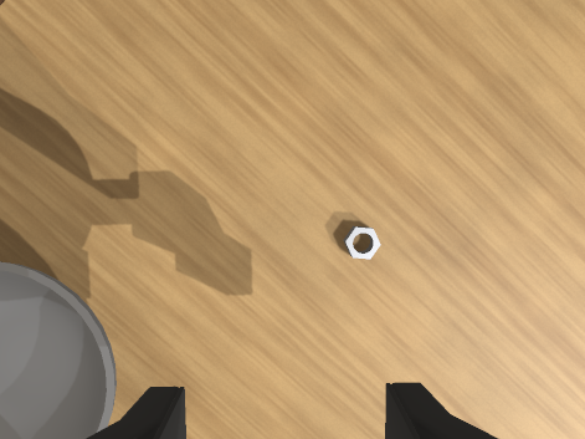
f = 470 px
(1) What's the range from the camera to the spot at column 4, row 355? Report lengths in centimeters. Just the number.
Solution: 19
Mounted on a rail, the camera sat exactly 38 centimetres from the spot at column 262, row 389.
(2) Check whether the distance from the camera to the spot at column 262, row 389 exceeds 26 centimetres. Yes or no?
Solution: Yes.
